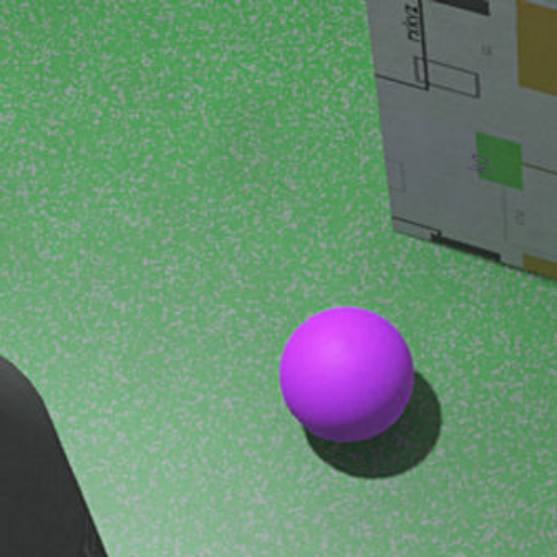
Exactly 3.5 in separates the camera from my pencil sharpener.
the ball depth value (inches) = 30.6
